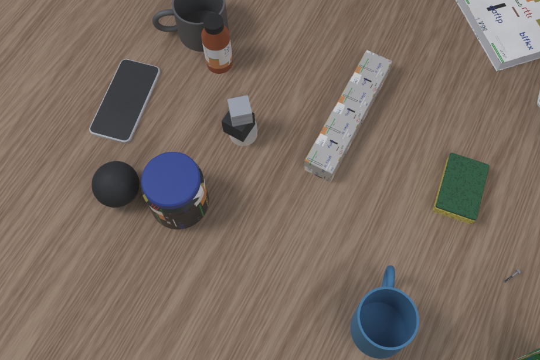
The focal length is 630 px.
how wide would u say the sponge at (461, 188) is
~60 mm
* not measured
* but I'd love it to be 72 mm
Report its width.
~60 mm
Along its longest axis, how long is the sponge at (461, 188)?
~94 mm
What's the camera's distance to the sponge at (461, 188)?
~907 mm
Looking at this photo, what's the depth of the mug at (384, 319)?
~846 mm
